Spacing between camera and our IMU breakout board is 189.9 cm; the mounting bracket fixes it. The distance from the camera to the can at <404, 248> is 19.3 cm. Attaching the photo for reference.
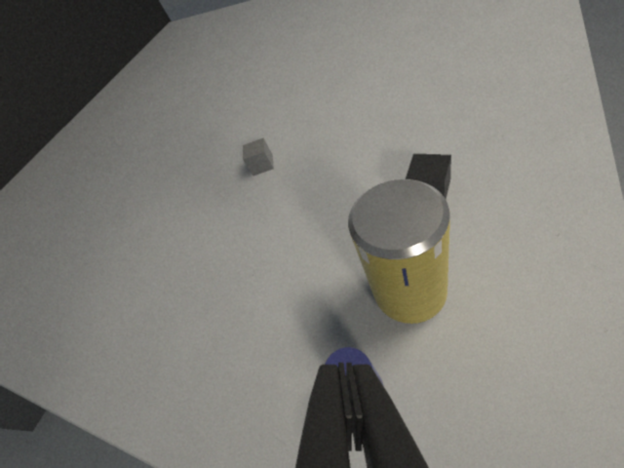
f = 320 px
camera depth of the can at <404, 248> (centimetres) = 19.3
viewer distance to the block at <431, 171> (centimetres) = 32.6
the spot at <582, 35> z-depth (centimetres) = 42.6
